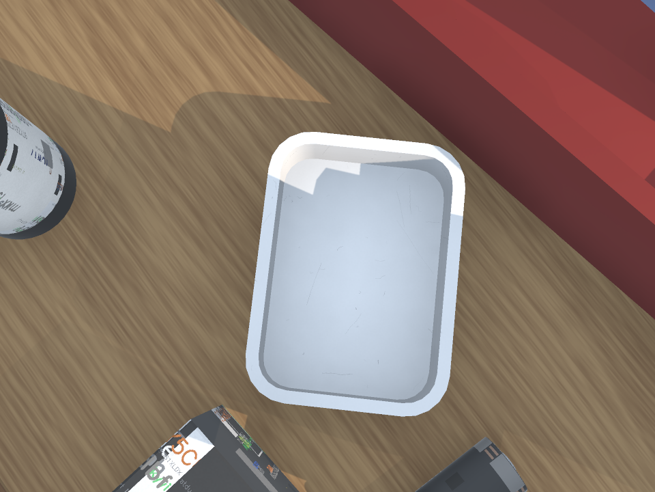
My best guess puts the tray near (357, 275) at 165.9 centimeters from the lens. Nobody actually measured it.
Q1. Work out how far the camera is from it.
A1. 32.1 centimeters

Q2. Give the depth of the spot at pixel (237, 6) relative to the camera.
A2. 34.3 centimeters

